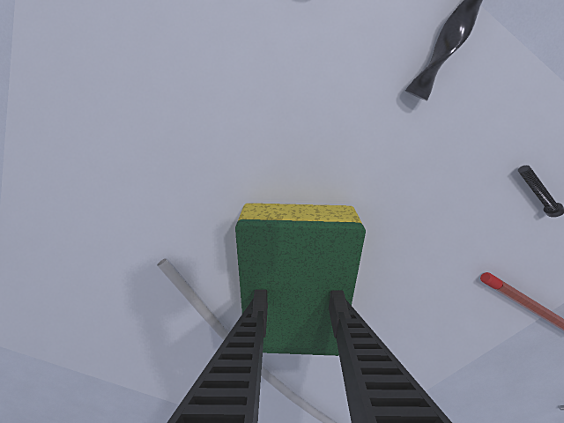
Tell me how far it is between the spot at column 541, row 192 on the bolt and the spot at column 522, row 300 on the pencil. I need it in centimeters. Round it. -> 8 centimetres
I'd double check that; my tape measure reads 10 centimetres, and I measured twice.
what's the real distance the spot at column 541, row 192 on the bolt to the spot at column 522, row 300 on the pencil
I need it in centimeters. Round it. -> 10 centimetres
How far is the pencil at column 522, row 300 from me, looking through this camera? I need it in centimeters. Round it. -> 21 centimetres
